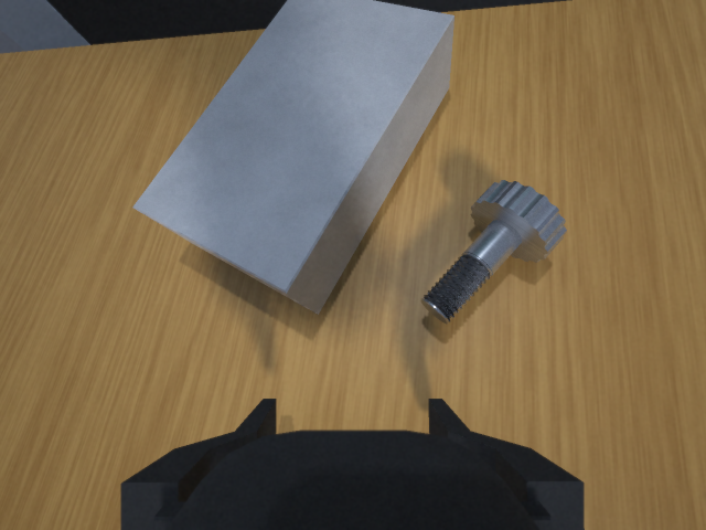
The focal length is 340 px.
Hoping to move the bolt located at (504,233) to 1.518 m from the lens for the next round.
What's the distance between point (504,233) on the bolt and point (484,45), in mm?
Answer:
141 mm
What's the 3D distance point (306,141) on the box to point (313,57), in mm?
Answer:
51 mm
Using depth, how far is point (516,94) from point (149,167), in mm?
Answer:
239 mm
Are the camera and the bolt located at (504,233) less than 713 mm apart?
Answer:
yes
